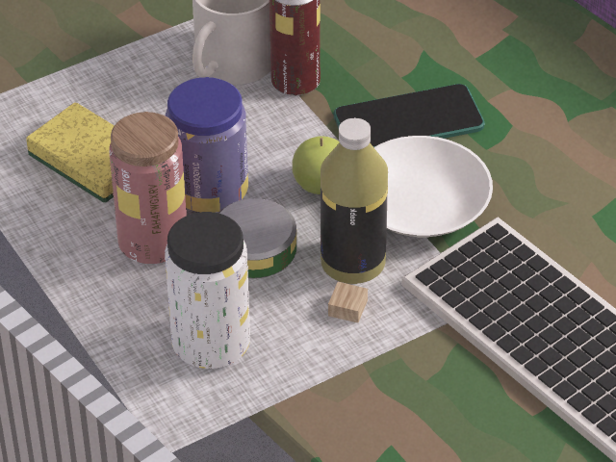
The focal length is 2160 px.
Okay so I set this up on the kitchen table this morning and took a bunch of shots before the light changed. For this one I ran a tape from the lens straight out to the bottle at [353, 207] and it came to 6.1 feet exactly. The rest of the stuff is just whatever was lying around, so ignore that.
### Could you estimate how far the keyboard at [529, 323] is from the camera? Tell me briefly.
It's 6.1 feet away.

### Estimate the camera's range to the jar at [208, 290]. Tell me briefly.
5.8 feet from the camera.

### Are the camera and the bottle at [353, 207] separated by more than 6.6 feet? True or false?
False

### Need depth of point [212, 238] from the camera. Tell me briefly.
The depth is 5.9 feet.

